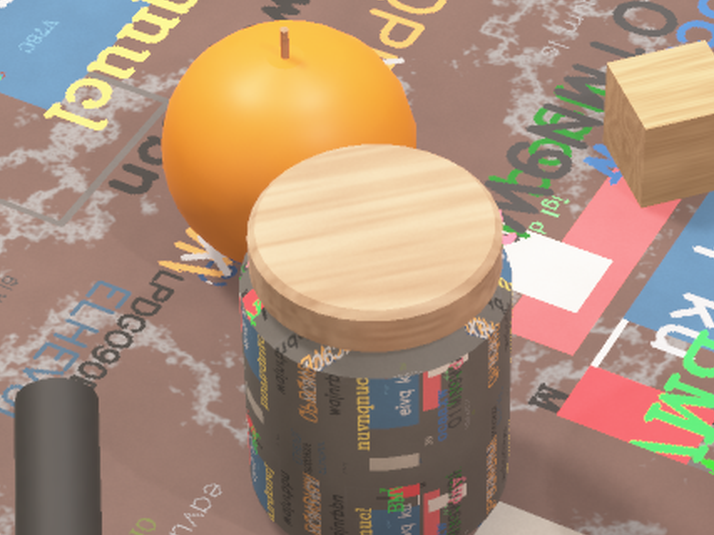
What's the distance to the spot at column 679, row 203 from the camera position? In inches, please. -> 38
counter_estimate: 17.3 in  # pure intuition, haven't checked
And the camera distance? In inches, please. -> 38
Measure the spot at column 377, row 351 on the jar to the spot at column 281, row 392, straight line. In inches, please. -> 1.3
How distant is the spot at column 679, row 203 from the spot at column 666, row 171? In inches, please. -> 0.5
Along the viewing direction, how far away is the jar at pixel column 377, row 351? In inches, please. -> 31.8
